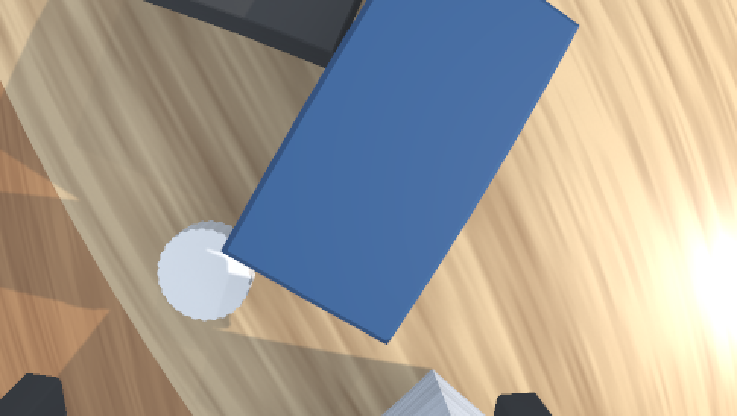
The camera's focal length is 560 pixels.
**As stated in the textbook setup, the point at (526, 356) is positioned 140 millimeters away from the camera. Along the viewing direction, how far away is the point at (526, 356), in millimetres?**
140

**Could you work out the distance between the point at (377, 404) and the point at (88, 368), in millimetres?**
78

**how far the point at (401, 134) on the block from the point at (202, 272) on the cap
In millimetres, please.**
60

